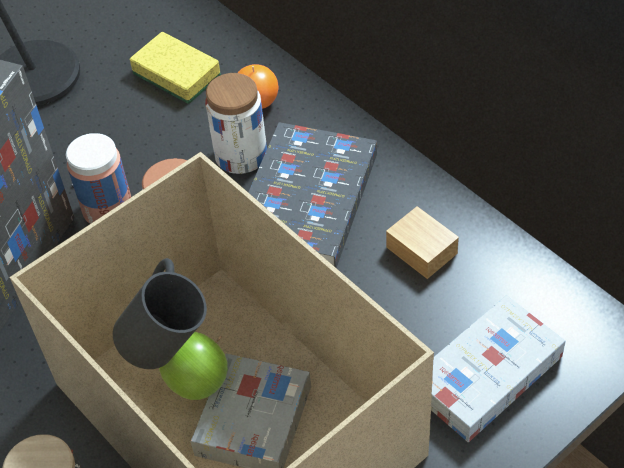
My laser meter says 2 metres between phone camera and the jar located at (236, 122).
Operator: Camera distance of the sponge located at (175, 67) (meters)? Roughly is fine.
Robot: 2.2 metres
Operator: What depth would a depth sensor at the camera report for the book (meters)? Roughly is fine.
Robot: 2 metres
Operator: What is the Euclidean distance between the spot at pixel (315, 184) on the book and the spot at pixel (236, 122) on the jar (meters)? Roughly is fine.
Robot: 0.2 metres
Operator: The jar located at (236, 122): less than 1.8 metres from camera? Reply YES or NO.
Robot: NO
